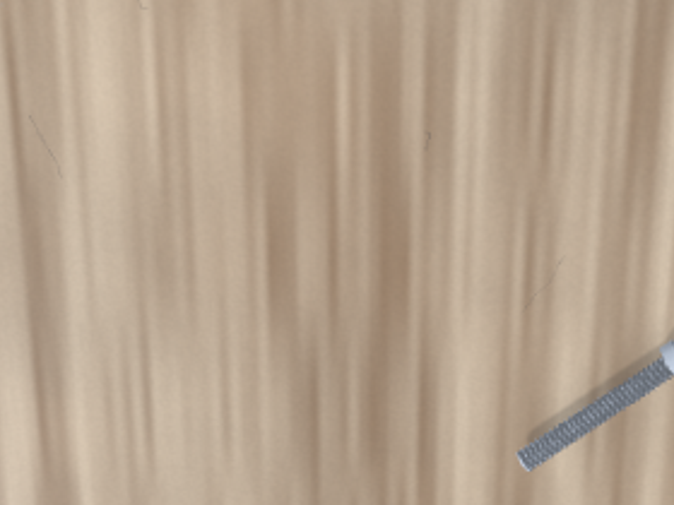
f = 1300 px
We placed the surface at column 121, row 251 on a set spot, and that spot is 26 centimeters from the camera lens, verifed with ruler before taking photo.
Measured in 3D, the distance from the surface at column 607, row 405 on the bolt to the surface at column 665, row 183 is 4.6 centimeters.
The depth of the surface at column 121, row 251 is 26 centimeters.
